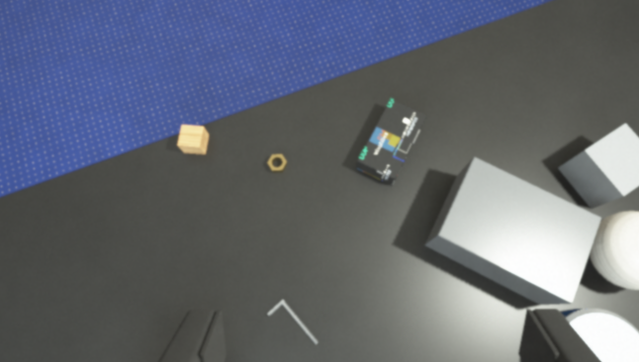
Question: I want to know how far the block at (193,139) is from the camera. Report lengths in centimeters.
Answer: In camera coordinates, the block at (193,139) has a depth of 42.6 centimeters.

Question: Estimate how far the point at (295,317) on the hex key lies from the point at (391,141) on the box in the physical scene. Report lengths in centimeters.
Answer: Measured in 3D, the distance from the point at (391,141) on the box to the point at (295,317) on the hex key is 18.4 centimeters.

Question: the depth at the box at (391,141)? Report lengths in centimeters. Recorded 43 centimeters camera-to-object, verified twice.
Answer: The range from the camera to the box at (391,141) is 43 centimeters.

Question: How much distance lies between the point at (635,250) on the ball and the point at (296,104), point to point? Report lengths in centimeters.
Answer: The distance from the point at (635,250) on the ball to the point at (296,104) is 33.8 centimeters.

